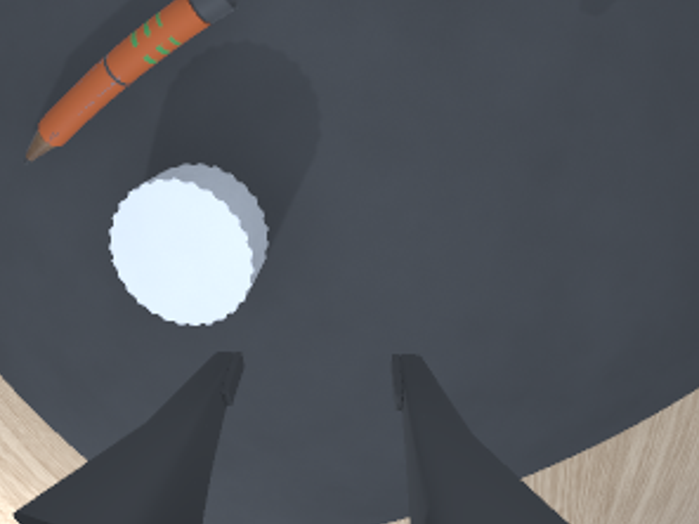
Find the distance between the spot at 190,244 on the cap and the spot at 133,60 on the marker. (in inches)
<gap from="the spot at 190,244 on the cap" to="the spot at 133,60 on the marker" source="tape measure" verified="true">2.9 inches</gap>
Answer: 2.9 inches.
